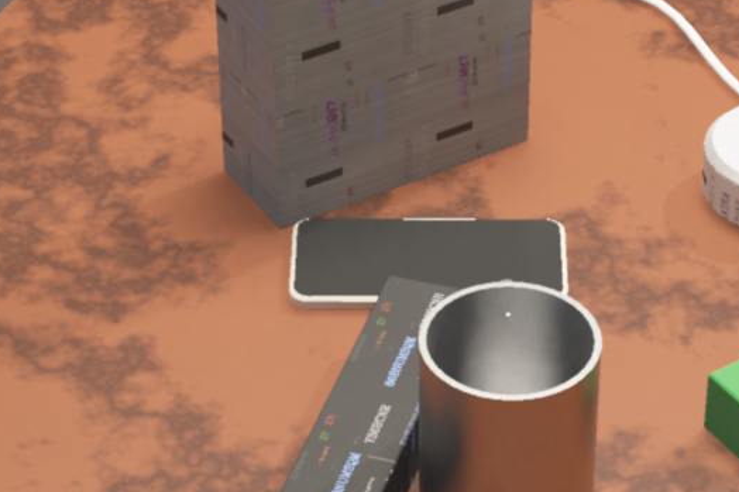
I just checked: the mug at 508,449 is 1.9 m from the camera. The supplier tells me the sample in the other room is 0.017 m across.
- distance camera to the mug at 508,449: 1.9 m
